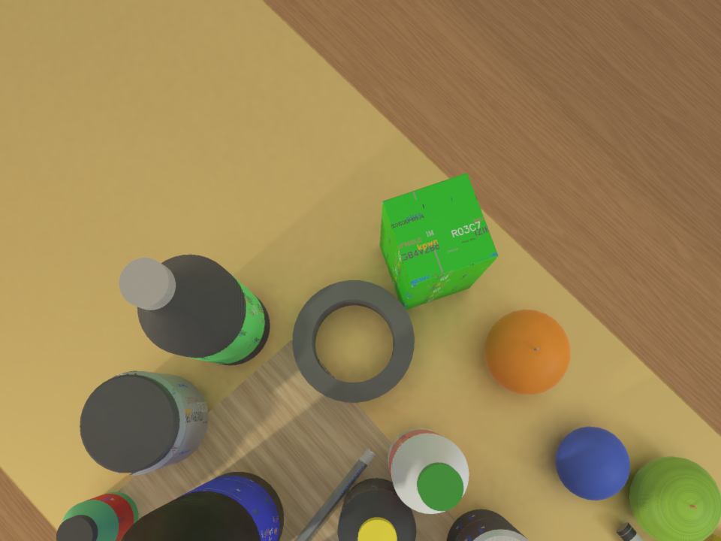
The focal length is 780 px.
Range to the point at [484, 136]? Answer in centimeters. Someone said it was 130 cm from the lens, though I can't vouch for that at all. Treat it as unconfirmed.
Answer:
approximately 147.7 cm
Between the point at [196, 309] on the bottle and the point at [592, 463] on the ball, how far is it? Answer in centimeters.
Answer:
approximately 37.3 cm
